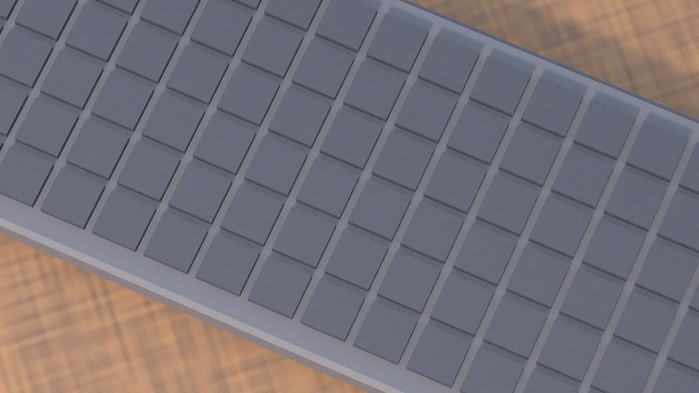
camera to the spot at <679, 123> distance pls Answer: 942 mm
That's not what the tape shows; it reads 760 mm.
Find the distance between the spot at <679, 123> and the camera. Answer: 760 mm
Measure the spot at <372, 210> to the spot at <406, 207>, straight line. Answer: 9 mm
